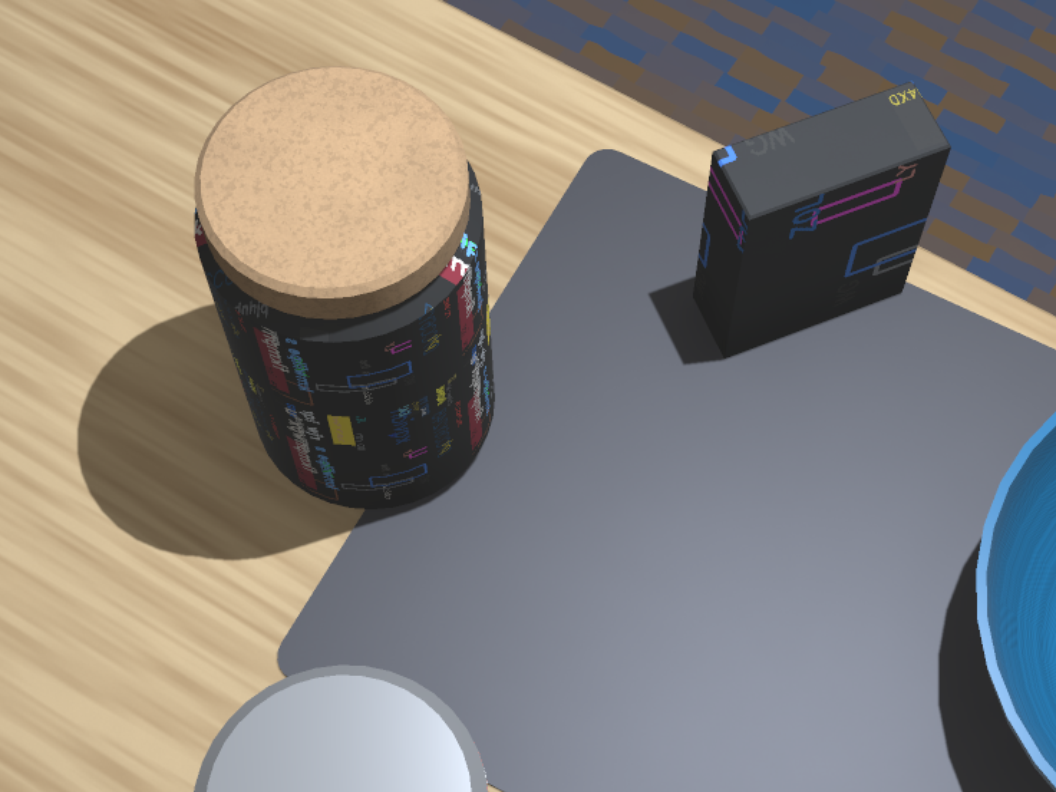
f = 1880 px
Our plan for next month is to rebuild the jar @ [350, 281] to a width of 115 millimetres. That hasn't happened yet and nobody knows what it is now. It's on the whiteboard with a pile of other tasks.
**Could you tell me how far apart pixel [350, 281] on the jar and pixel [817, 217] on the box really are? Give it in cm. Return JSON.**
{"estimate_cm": 15.9}

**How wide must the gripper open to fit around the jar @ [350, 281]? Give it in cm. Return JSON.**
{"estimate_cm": 7.6}

